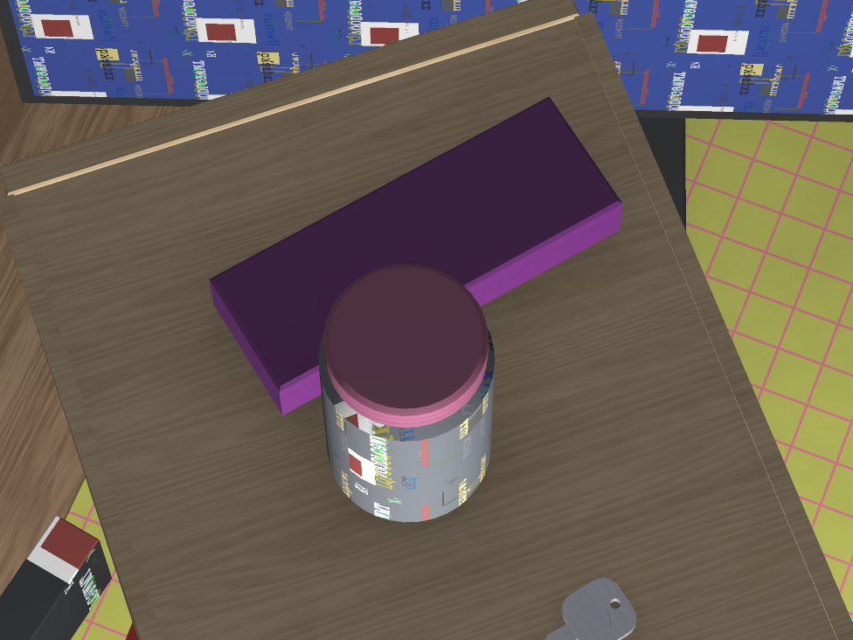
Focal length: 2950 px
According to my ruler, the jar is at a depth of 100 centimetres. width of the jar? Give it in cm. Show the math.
Distance = 100.0 cm (your figure)
Endpoints: (322, 393), (493, 393)
Size in the image = 493 - 322 = 171 px
Physical size = distance · size in the image / focal length = 100.0 · 171 / 2950 = 5.8 cm
